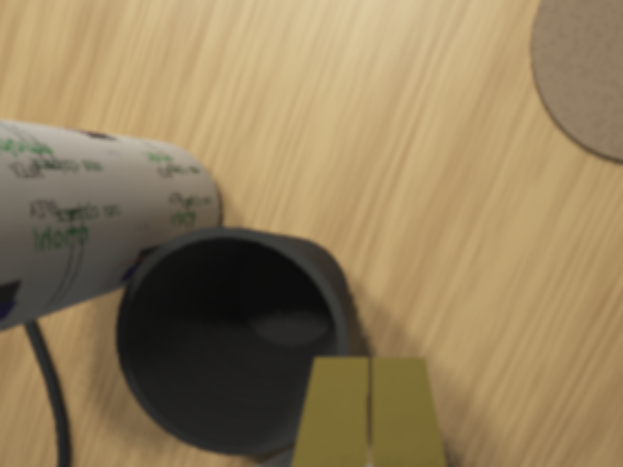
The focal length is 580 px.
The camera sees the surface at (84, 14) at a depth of 0.25 meters.
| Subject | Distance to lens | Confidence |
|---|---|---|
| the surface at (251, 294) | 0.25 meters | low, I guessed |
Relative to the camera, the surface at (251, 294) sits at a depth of 0.24 meters.
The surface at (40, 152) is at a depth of 0.15 meters.
